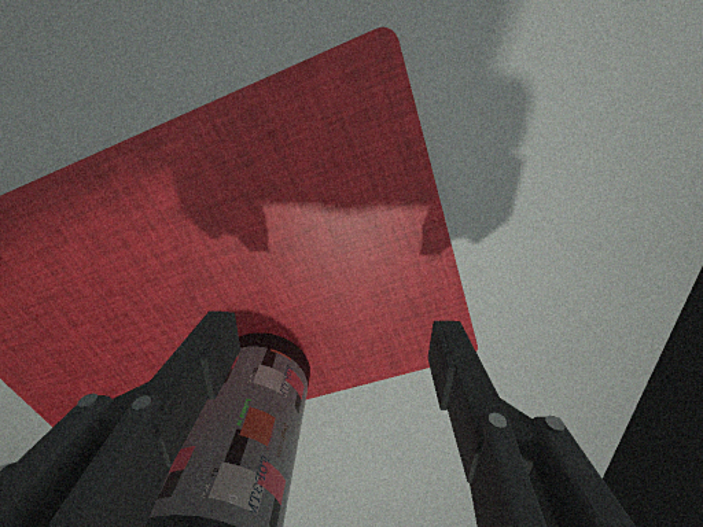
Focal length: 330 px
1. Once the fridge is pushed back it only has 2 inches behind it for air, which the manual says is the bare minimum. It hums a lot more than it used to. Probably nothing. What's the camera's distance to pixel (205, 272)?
8.2 inches.
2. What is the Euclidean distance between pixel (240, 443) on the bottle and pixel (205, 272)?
4.1 inches.
